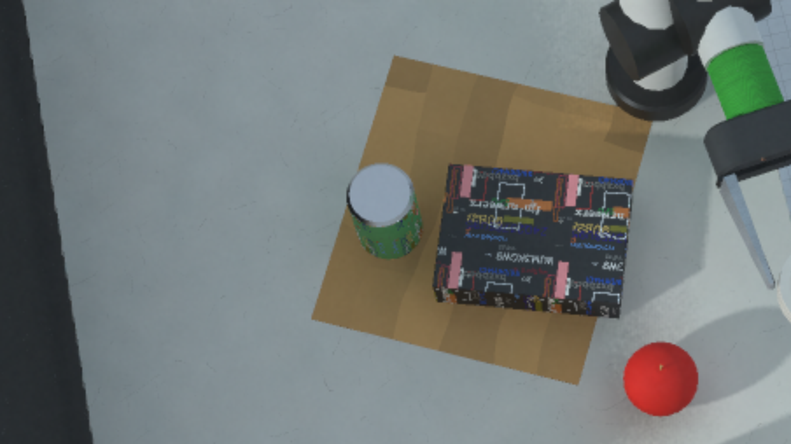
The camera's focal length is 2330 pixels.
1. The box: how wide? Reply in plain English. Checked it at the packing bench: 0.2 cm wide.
About 0.2 m, going by the photo. Is 0.2 cm a typo?
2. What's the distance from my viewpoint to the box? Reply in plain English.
About 2.54 m.
